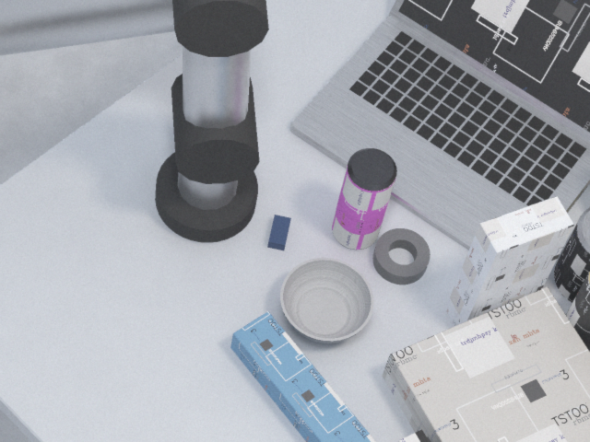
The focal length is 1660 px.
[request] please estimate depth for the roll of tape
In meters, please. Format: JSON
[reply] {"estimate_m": 1.81}
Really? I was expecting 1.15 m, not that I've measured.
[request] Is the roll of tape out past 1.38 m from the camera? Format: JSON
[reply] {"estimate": true}
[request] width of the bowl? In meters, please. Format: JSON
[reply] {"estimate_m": 0.1}
